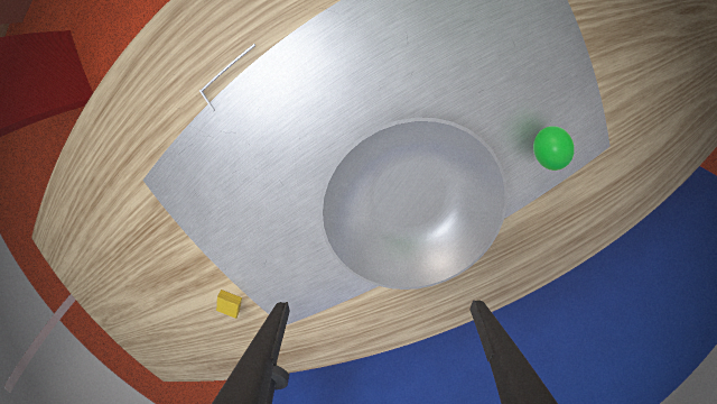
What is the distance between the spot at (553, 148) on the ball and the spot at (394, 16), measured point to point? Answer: 193 mm
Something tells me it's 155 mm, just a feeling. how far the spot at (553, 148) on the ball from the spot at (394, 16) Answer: 193 mm
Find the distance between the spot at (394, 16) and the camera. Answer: 202 mm
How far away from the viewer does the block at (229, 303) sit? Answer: 334 mm
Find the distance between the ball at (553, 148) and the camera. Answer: 213 mm
